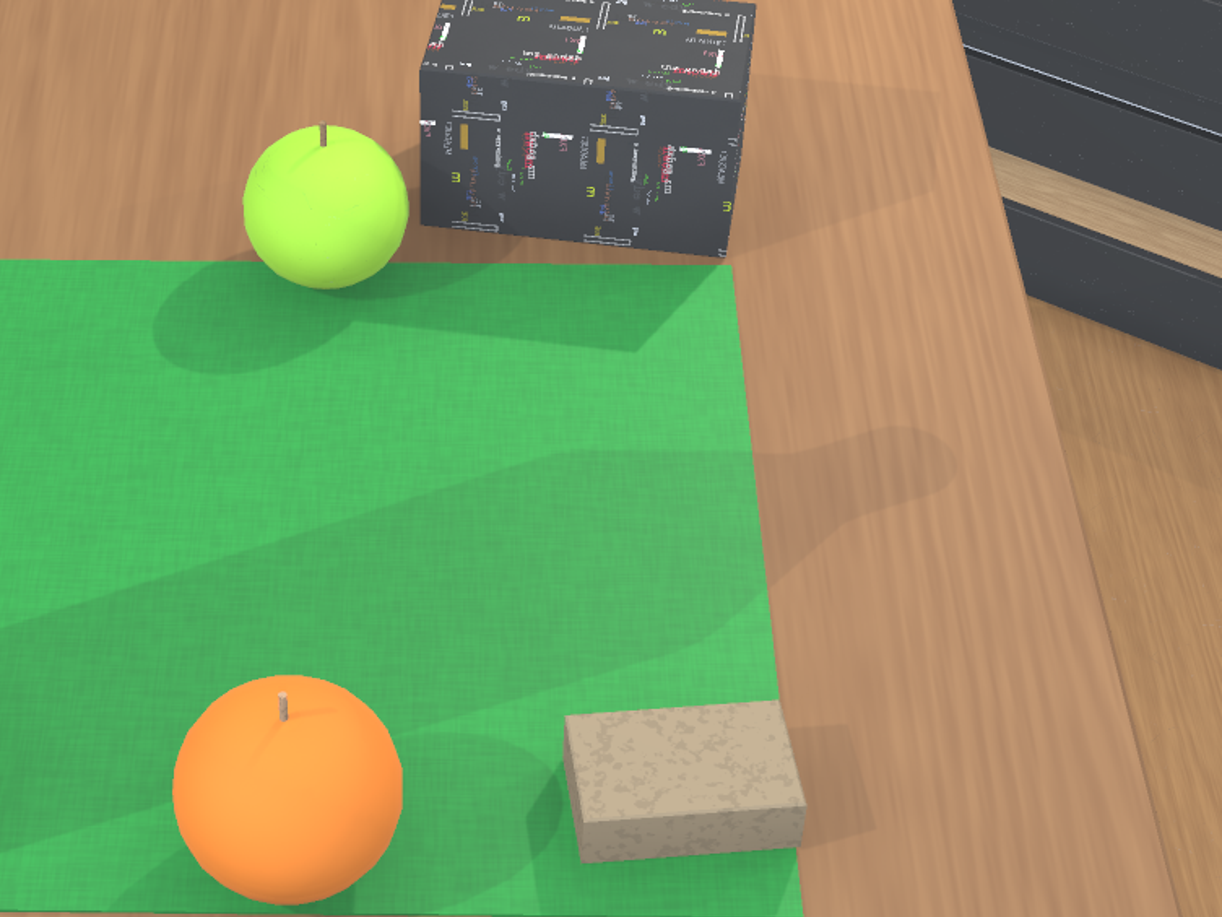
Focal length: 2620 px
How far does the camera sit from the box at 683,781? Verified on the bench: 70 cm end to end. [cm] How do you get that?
70 cm can't be right, so I'll go by the picture.
Actual span ~ 7.0 cm
Opposite edges: (570, 789), (797, 772)
Span in pixels = sqrt((797 - 570)**2 + (789 - 772)**2) = 228 px
Distance from the camera = focal length * actual span / span in pixels = 2620 * 7.0 / 228 = 80.4 cm
